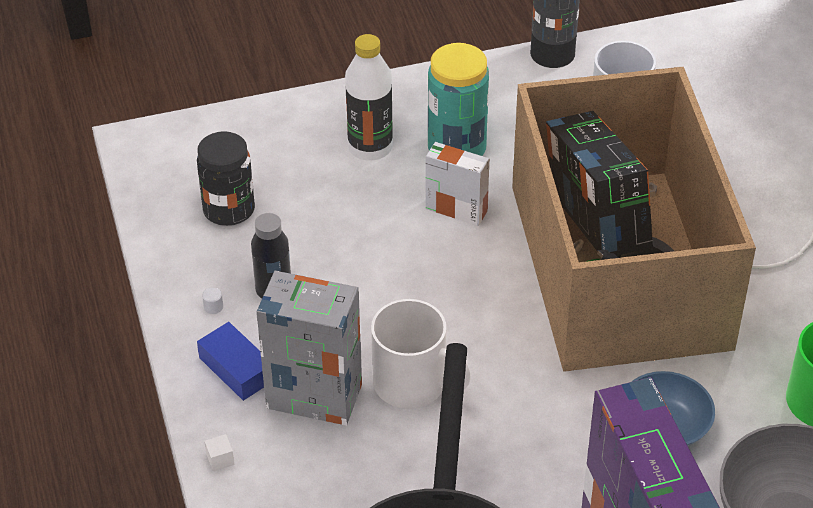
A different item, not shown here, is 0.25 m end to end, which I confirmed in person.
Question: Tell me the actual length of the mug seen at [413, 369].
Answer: Approx. 0.12 m.

